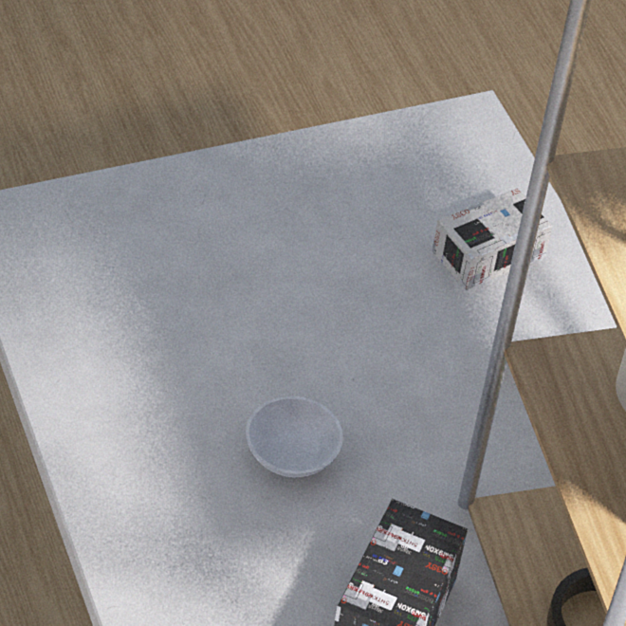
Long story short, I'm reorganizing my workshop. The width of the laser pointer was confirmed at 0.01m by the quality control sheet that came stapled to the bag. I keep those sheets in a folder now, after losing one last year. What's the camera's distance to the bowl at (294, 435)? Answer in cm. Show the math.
Physical size ≈ 8.5 cm
Edge pixels: (246, 436), (342, 436)
Size in pixels = 342 - 246 = 96 px
Focal length ≈ 2170 px
Depth = focal length · physical size / size in pixels = 2170 · 8.5 / 96 = 192.1 cm
